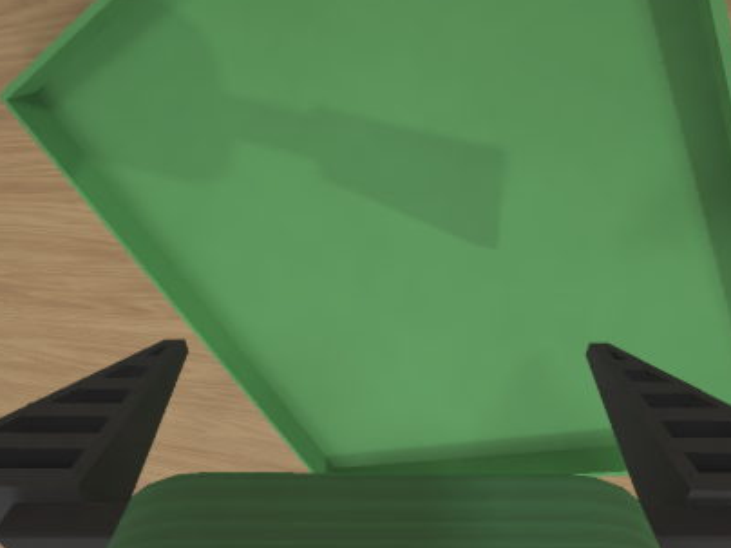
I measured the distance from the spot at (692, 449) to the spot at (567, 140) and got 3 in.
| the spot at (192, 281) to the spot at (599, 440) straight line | 6.8 in |
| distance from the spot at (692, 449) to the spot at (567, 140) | 3 in |
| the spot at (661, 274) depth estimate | 5.1 in |
